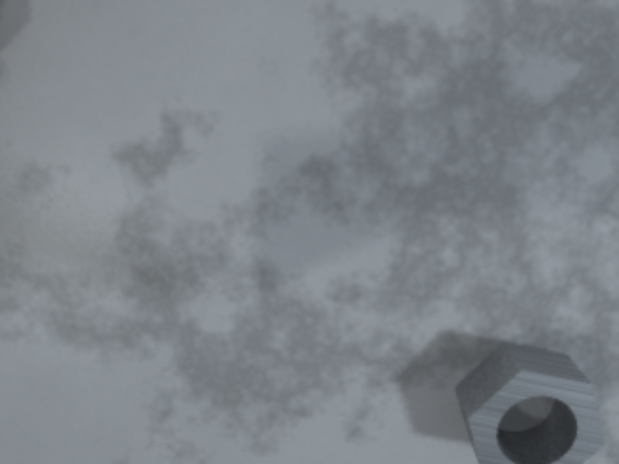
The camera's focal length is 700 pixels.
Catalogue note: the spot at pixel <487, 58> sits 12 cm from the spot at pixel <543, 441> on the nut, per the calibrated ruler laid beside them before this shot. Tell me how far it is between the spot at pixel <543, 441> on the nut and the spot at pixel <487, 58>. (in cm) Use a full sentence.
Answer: A straight line from the spot at pixel <543, 441> on the nut to the spot at pixel <487, 58> would be 12cm long.
